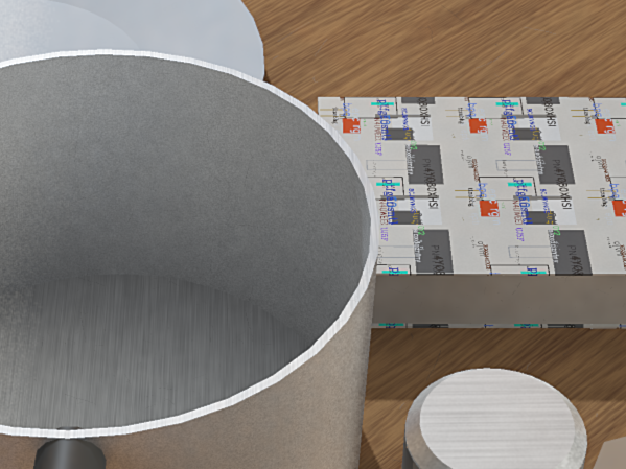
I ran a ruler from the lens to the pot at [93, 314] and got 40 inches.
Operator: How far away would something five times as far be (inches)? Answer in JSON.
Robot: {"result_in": 200}
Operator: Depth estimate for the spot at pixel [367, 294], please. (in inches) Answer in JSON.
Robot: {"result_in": 32.4}
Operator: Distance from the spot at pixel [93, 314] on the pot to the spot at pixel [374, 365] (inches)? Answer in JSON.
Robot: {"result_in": 6.2}
